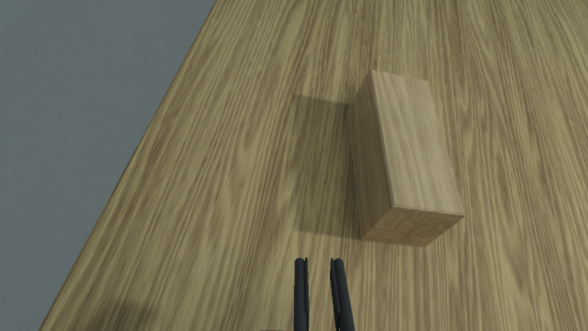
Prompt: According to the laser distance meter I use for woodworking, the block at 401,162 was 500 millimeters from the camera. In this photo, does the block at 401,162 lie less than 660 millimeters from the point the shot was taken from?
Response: Yes

